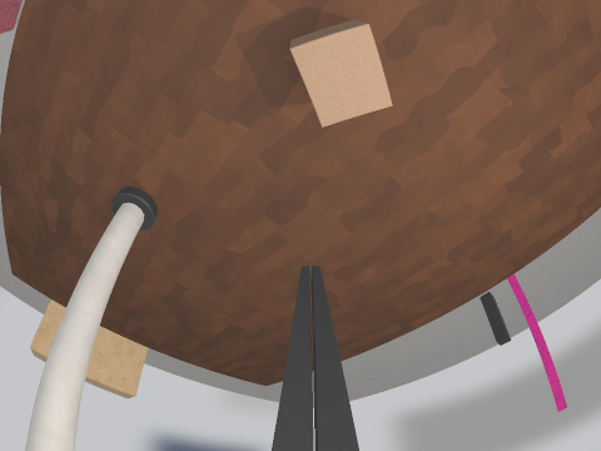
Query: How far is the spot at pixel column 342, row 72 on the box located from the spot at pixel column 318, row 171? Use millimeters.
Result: approx. 189 millimeters
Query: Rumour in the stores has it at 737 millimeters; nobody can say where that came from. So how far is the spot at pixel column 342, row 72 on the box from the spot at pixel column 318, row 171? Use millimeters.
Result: approx. 189 millimeters
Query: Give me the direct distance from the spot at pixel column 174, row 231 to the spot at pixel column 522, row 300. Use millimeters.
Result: approx. 2440 millimeters
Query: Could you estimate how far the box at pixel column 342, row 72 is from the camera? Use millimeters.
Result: approx. 251 millimeters
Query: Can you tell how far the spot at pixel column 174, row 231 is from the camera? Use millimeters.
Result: approx. 509 millimeters
